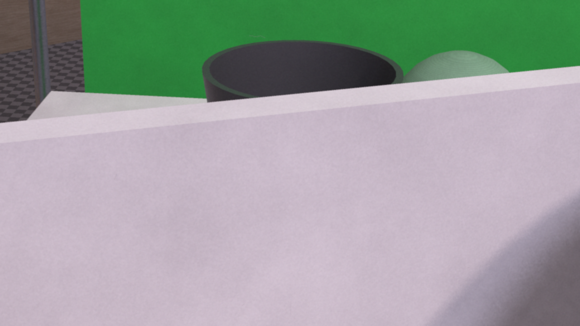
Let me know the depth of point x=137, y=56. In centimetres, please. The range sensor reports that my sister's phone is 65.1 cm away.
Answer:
75.1 centimetres
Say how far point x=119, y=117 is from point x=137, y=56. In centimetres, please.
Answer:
49.2 centimetres
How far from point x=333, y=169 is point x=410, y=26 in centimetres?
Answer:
45.9 centimetres
